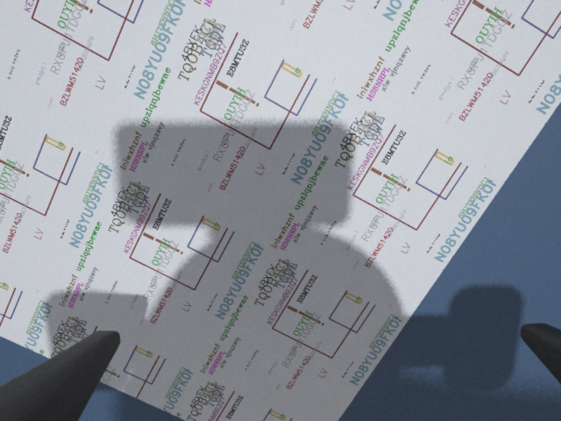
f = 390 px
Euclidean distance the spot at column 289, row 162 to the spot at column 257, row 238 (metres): 0.028
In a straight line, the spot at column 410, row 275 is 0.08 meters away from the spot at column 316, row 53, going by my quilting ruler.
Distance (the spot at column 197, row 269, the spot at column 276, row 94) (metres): 0.065
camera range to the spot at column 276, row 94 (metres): 0.121
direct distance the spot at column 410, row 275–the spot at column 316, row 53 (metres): 0.08
